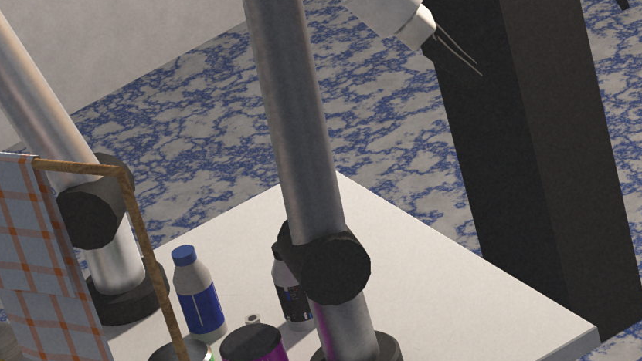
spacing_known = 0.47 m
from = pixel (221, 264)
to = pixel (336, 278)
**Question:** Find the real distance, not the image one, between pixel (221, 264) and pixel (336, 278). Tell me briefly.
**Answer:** Using the given value, 0.47 m.

